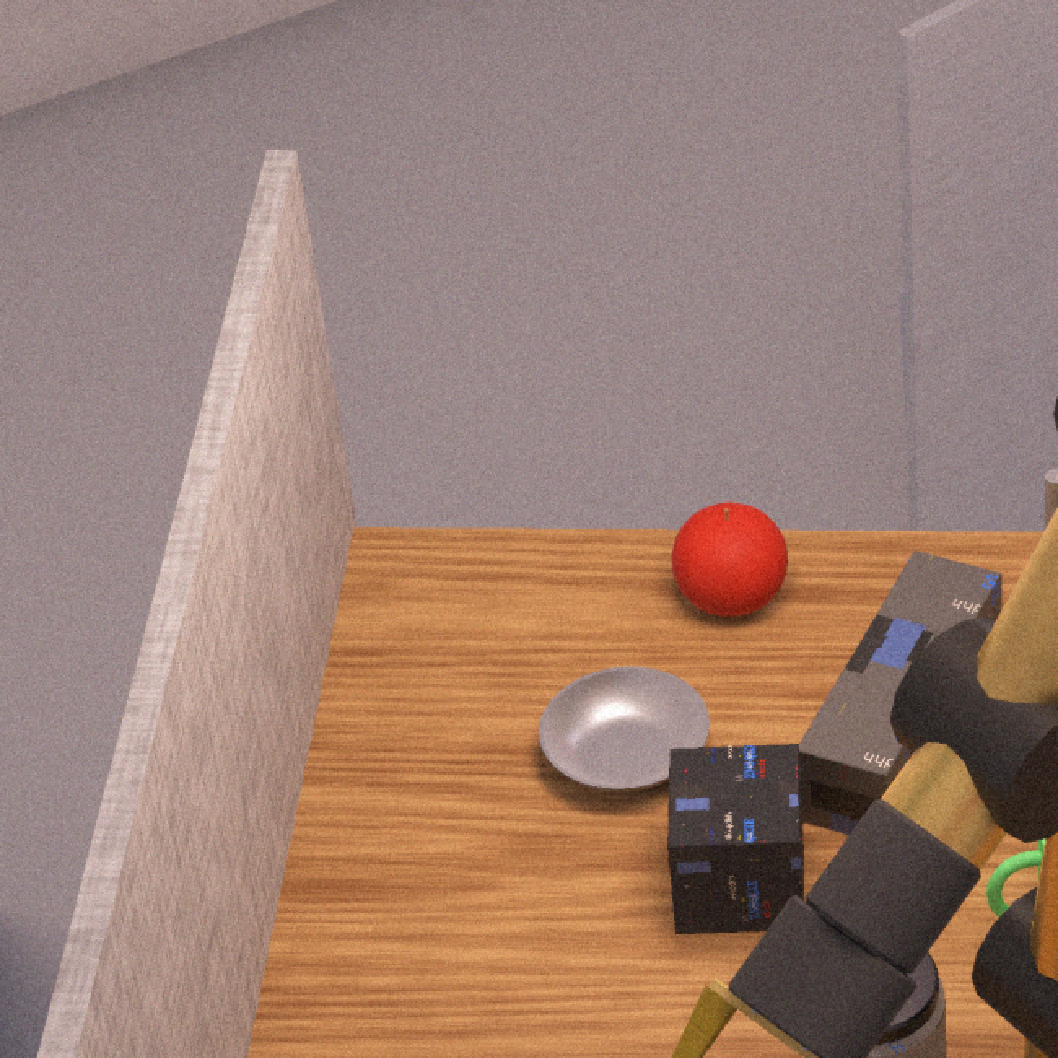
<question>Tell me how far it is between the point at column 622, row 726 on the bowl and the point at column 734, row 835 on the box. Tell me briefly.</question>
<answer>Around 22 centimeters.</answer>
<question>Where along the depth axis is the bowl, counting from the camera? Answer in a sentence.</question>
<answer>I'd estimate 261 centimeters.</answer>
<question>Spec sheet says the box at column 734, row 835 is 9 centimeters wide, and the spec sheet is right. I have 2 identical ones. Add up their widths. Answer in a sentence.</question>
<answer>It works out to 18 centimeters.</answer>
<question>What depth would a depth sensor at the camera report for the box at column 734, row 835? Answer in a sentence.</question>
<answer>That's 251 centimeters.</answer>
